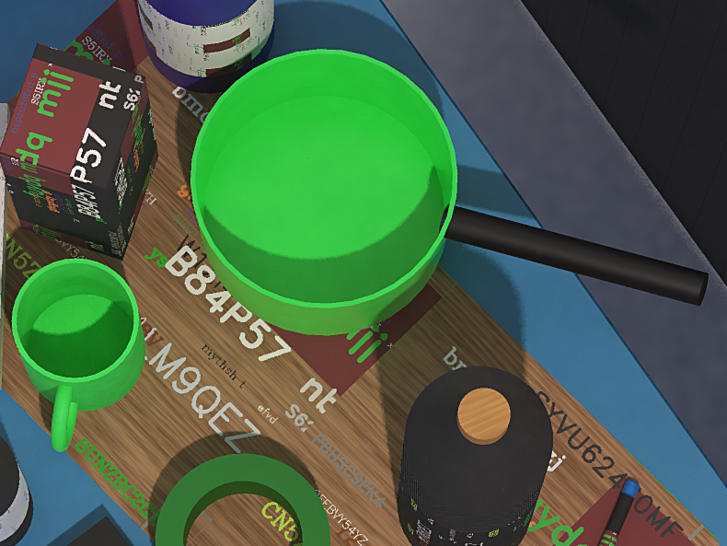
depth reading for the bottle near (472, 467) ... 223 centimetres.
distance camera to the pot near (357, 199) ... 253 centimetres.
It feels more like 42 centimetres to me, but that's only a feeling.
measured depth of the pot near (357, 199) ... 253 centimetres.
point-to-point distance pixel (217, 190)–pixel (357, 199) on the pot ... 9 centimetres.
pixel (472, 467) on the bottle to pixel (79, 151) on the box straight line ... 32 centimetres.
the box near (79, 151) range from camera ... 234 centimetres.
